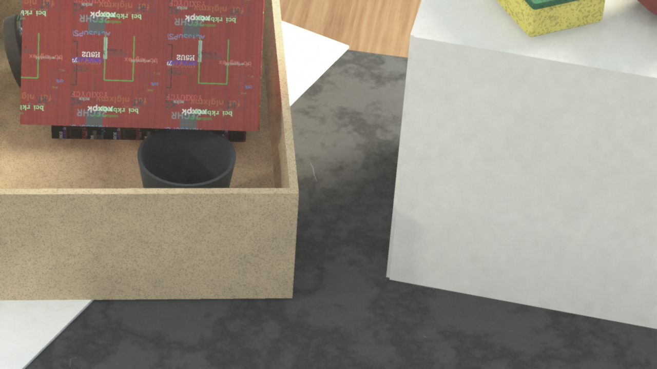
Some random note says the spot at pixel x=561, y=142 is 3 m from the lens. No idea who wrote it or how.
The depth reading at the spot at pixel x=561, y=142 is 1.8 m.
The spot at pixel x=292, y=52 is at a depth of 2.1 m.
